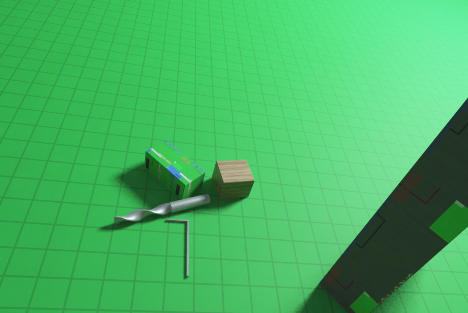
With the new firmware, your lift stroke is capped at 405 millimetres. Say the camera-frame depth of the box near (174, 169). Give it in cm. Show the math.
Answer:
Actual span ≈ 7.4 cm
Edges: (151, 148), (197, 190)
Span in the image = sqrt((197 - 151)^2 + (190 - 148)^2) = 62 px
Focal length ≈ 380 px
Distance = focal length * actual span / span in the image = 380 * 7.4 / 62 = 45.4 cm
